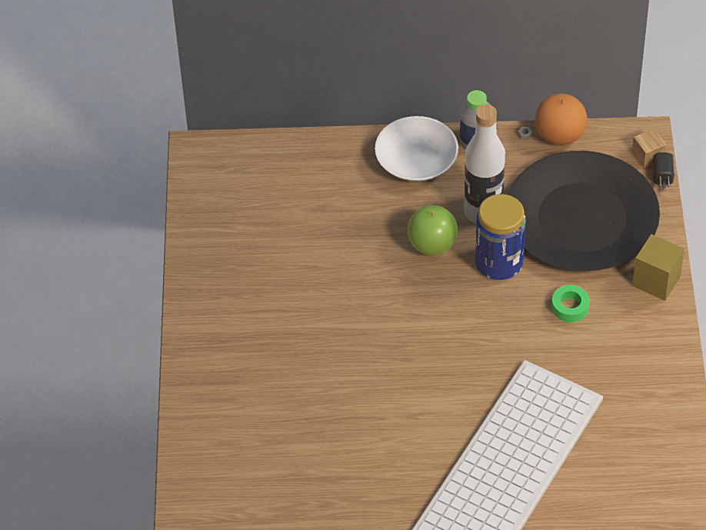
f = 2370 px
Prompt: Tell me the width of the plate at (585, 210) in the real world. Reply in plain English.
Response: I'd estimate 0.7ft.

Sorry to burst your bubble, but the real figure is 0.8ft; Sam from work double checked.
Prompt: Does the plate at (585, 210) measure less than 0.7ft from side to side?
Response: no

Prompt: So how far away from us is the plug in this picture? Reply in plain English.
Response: The camera is 13.9ft from the plug.

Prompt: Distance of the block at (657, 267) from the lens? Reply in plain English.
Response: That's 13.3ft.

